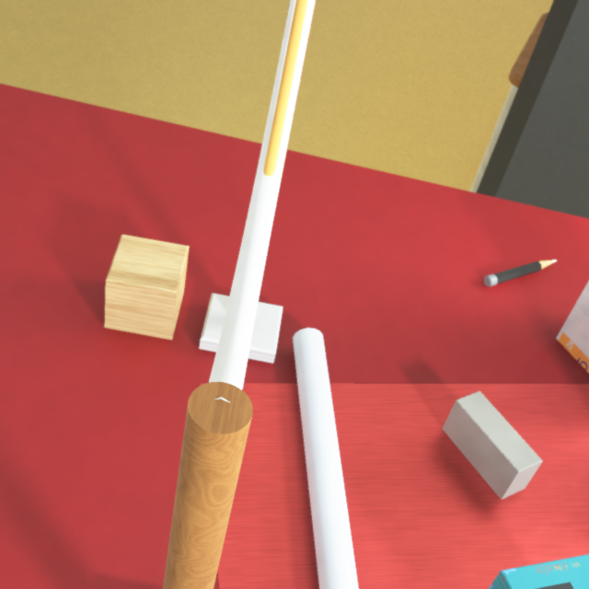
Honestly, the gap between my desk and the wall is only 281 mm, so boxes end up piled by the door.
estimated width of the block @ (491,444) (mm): 41
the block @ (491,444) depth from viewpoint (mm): 622
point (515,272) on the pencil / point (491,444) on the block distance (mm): 234
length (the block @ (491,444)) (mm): 77
